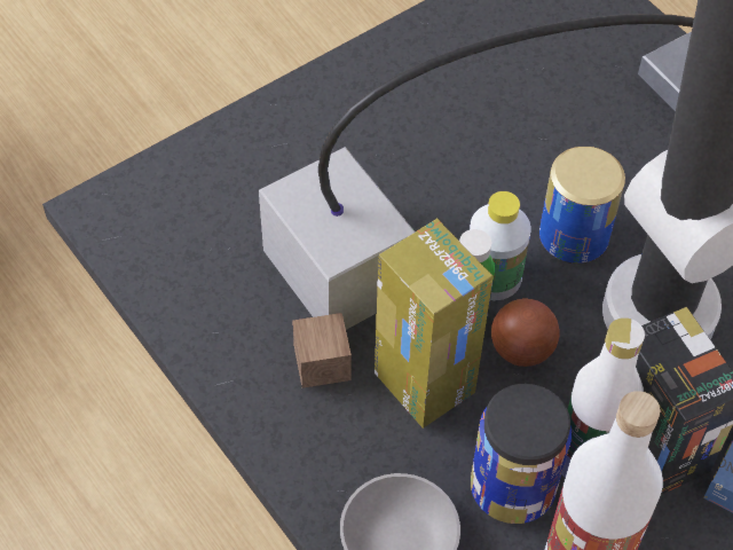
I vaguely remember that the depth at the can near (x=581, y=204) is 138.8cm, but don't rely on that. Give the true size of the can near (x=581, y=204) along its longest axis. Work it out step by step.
Depth ~ 147.1 cm
Edge pixels: (566, 261), (594, 148)
Size in the image = sqrt((594 - 566)**2 + (261 - 148)**2) = 116 px
Focal length ~ 1440 px
True size = depth * size in the image / focal length = 147.1 * 116 / 1440 = 11.8 cm
